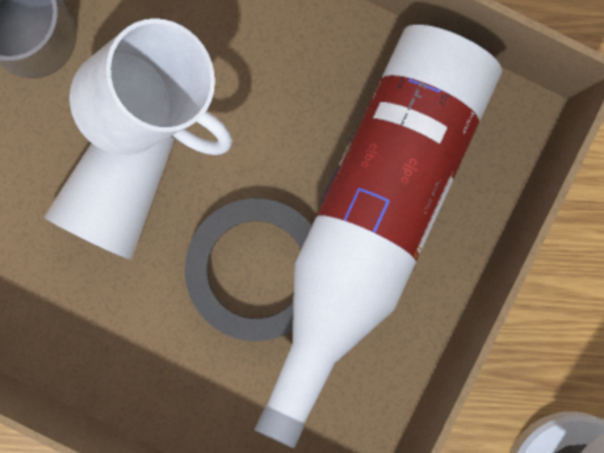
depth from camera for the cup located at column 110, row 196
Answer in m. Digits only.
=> 1.052
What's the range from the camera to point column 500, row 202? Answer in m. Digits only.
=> 1.127
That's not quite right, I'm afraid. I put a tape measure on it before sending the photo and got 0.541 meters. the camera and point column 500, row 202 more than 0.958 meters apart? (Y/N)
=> N
